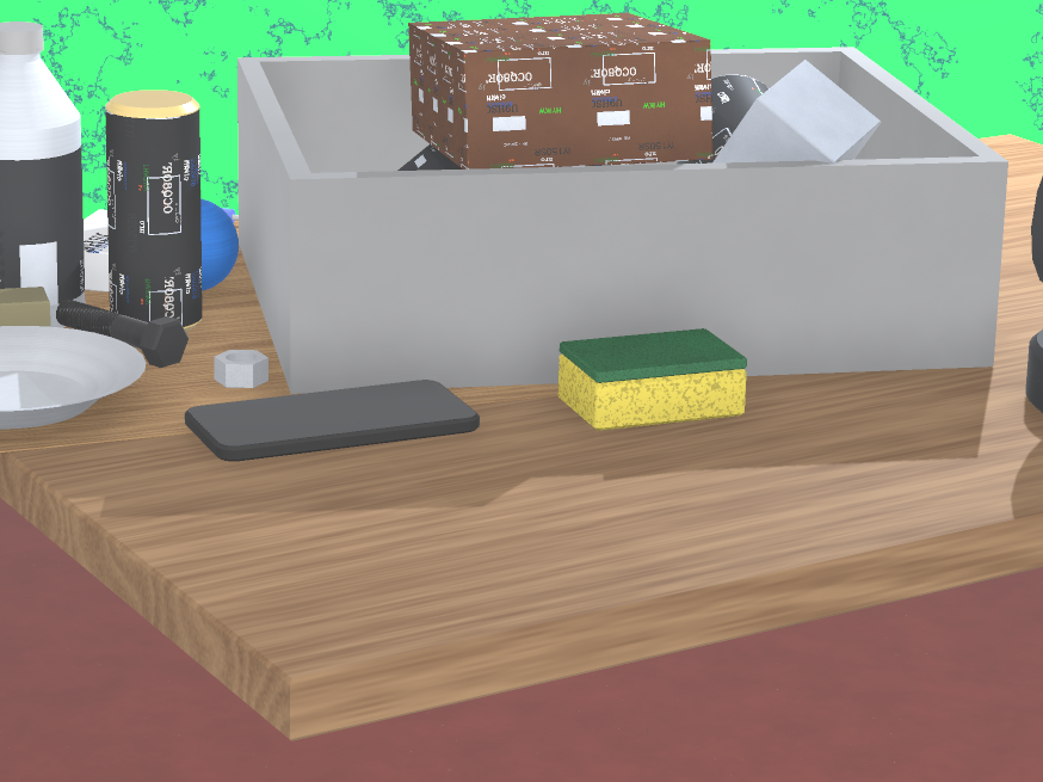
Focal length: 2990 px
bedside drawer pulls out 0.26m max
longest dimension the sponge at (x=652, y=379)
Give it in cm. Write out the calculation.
Distance ≈ 160.2 cm
Edges: (559, 388), (744, 370)
Size in pixels = √((744 − 559)² + (388 − 370)²) = 186 px
Physical size = distance × size in pixels ÷ focal length = 160.2 × 186 ÷ 2990 = 10.0 cm
